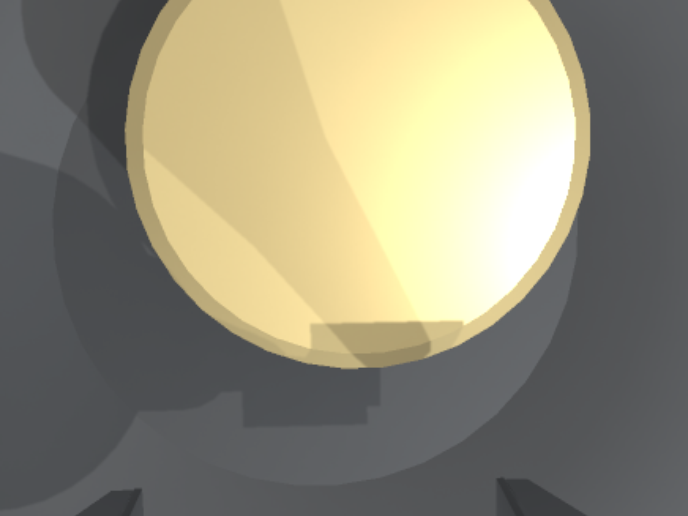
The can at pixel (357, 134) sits 147 millimetres from the camera.
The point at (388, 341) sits 154 millimetres from the camera.
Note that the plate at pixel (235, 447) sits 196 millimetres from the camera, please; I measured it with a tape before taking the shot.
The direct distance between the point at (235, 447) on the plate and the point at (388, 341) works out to 61 millimetres.
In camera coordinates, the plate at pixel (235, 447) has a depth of 196 millimetres.
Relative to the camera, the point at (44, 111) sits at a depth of 179 millimetres.
